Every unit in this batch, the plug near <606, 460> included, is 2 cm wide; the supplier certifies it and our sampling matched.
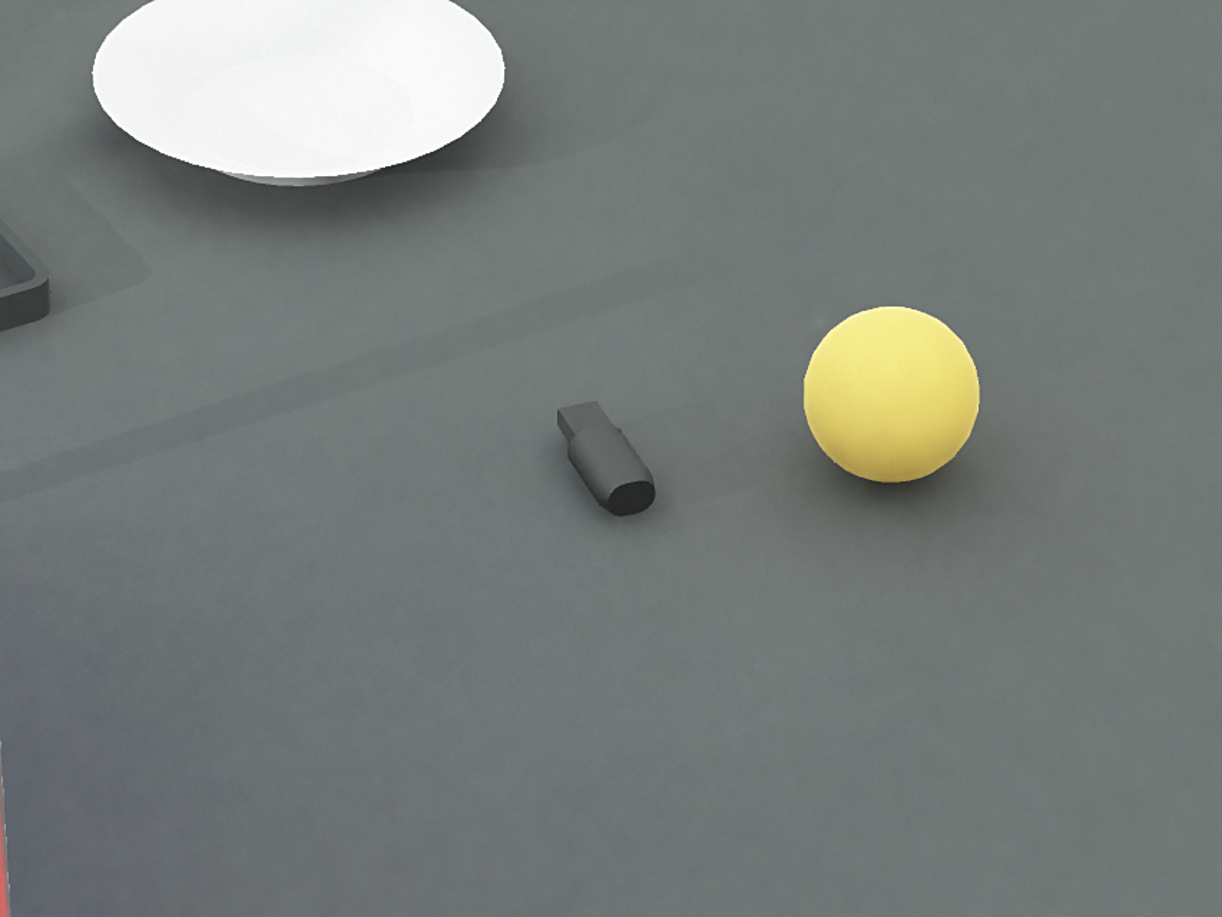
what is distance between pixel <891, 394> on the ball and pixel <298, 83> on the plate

33 cm

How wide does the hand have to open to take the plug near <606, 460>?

2 cm

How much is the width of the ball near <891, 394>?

6 cm

